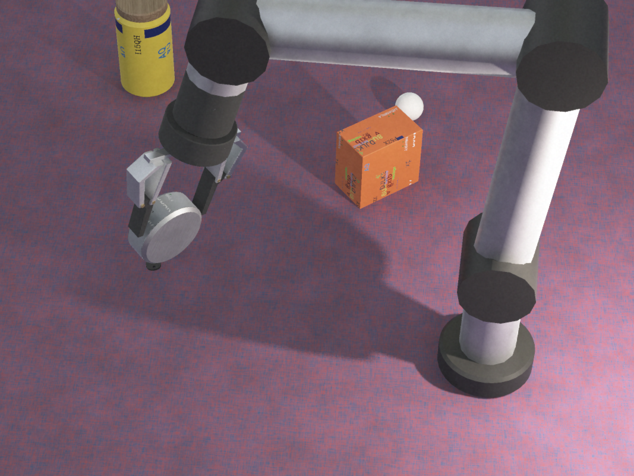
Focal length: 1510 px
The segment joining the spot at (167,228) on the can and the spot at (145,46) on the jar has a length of 45cm.
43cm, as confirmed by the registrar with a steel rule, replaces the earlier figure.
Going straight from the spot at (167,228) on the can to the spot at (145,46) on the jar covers 43cm.
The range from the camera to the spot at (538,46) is 134cm.
